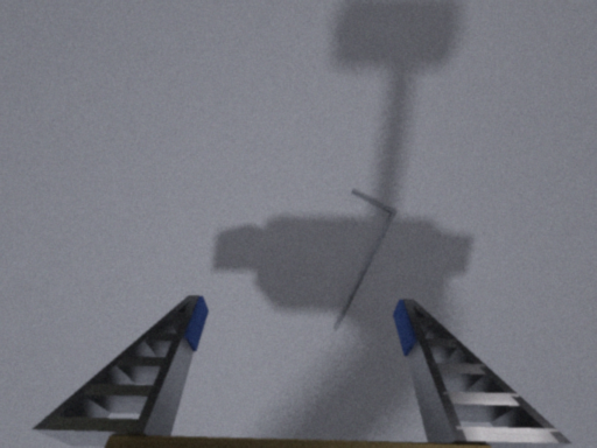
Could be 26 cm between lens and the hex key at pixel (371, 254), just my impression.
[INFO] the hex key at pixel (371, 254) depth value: 16 cm
